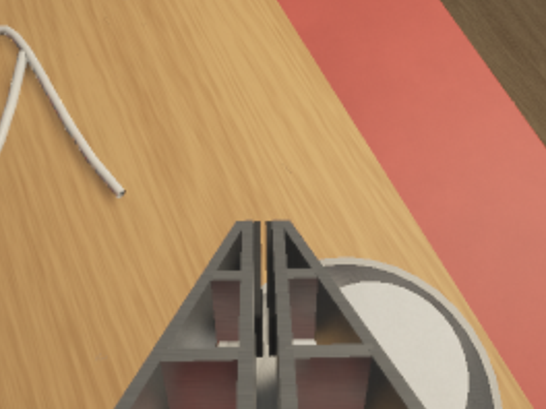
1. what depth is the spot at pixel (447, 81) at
Approx. 31.8 cm
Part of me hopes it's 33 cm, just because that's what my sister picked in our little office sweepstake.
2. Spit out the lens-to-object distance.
Approx. 31.8 cm
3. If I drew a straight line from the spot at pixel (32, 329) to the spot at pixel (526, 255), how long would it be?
Approx. 22.3 cm
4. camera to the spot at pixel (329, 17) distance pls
Approx. 33.4 cm
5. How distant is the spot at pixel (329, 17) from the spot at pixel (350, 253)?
Approx. 14.1 cm
